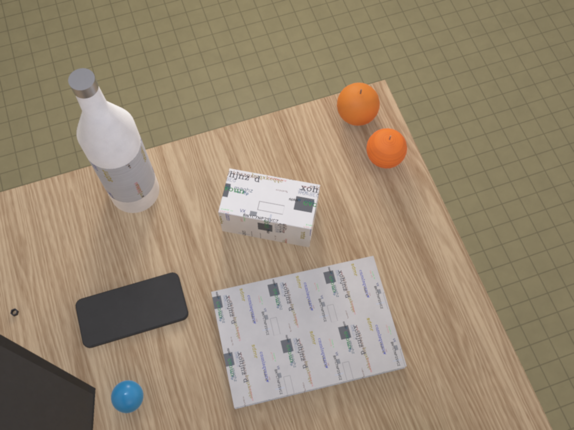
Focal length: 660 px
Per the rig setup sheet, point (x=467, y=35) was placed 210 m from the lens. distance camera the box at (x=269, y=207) 94cm
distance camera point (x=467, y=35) It looks closer to 205.4cm, so I'd double-check that 210 m.
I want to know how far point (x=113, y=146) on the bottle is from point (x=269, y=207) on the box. 23.2cm
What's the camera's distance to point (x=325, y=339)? 92.7cm
